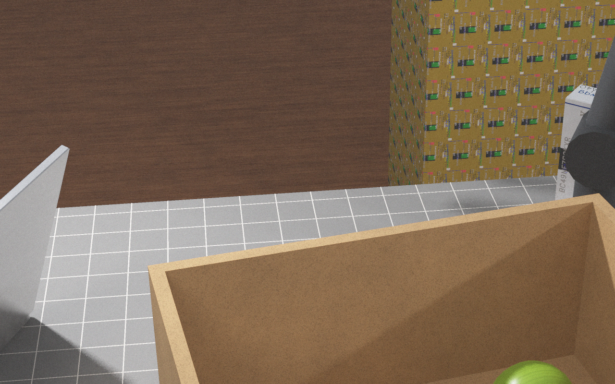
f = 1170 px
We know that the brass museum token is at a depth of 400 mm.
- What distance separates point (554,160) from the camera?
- 2542 mm
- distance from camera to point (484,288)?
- 1033 mm
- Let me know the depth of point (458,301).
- 1032 mm
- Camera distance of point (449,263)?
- 1009 mm
